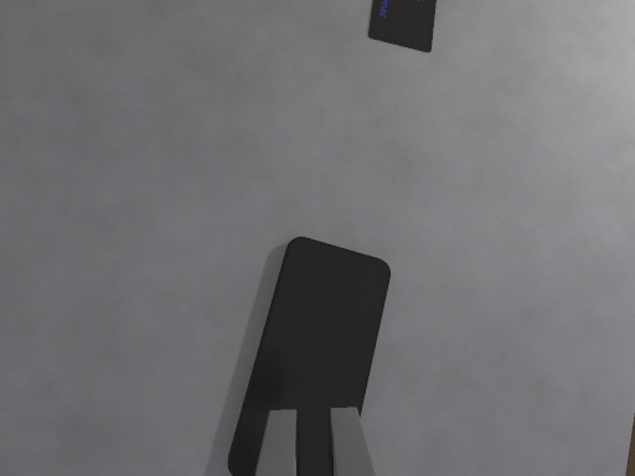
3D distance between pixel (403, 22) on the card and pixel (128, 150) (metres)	0.239
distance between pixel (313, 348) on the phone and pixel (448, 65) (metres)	0.252
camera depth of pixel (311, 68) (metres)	0.326
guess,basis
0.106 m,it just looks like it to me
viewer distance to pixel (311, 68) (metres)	0.326
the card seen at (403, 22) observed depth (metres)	0.348
